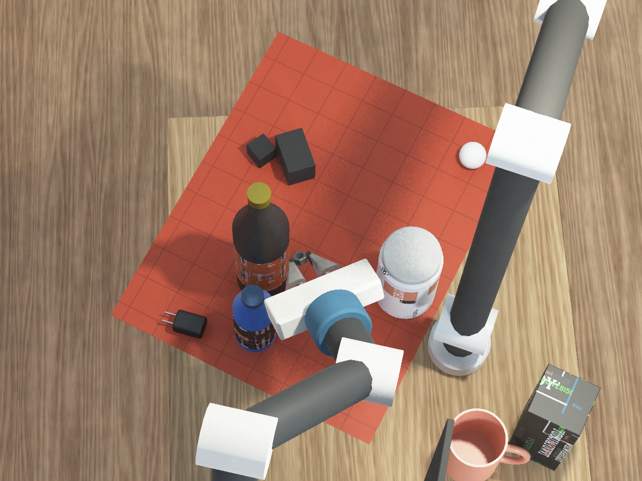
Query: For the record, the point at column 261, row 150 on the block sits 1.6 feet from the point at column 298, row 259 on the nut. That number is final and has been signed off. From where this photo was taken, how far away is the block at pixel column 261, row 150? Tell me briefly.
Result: 9.4 feet.
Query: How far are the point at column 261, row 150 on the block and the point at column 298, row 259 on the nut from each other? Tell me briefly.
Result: Straight line: 1.6 feet.
